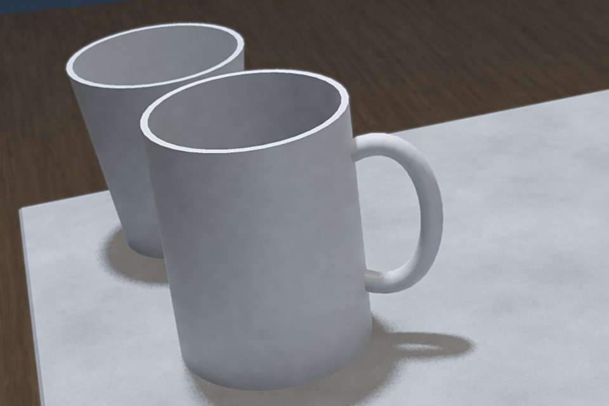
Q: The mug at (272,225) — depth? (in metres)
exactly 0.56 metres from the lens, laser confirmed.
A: 0.56 metres
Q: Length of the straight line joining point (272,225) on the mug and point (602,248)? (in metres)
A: roughly 0.199 metres
